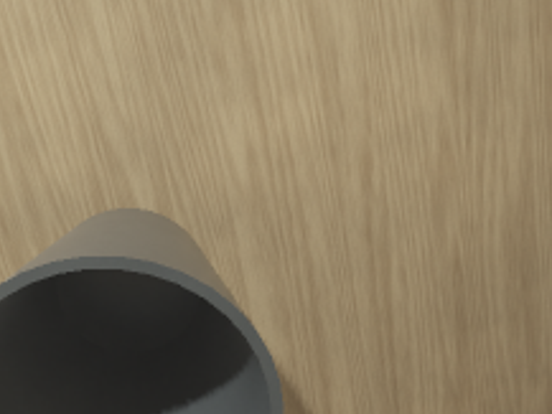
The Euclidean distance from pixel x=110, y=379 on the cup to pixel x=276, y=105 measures 111 mm.
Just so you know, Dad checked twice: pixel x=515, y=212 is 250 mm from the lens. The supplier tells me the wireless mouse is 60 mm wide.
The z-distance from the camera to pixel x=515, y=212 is 250 mm.
